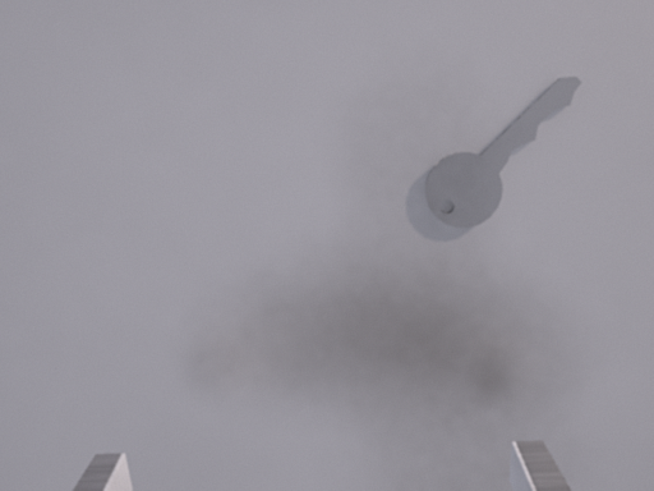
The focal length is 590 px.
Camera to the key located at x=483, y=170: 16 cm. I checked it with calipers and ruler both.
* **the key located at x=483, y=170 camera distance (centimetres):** 16
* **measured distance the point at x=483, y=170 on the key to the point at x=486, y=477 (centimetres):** 9.2
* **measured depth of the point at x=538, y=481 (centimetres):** 13.4
